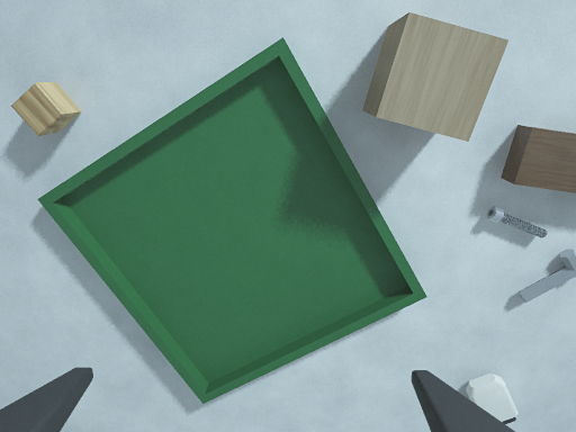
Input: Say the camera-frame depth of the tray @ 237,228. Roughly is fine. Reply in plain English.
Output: The camera is separated from the tray @ 237,228 by 27 cm.
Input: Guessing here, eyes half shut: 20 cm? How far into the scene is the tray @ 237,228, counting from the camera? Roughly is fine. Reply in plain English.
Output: Relative to the camera, the tray @ 237,228 sits at a depth of 27 cm.
